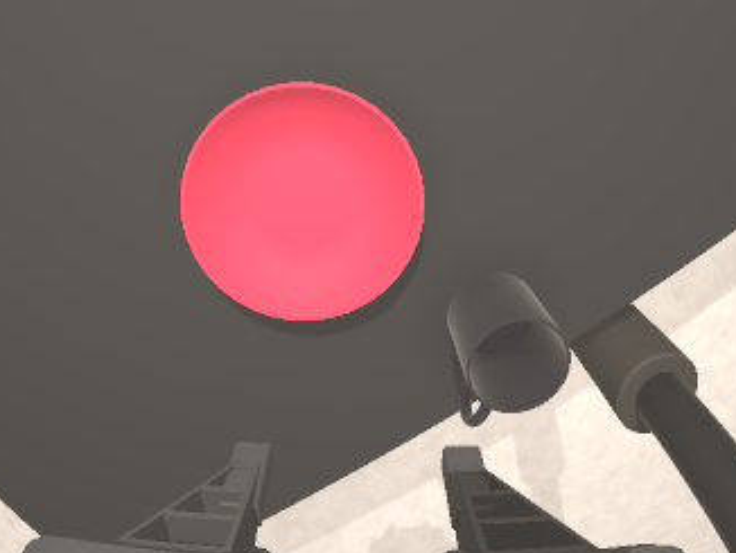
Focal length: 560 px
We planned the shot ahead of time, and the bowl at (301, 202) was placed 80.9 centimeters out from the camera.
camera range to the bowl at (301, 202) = 80.9 centimeters
